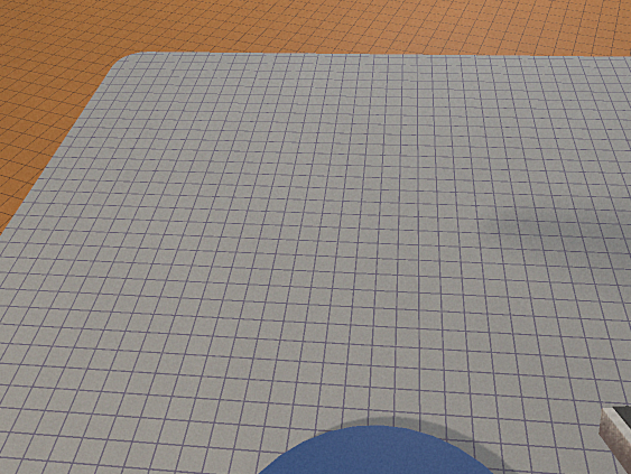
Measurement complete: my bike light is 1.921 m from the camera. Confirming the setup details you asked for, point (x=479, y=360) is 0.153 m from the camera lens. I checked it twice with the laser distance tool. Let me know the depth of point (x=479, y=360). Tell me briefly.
The distance from the camera to point (x=479, y=360) is 0.153 m.
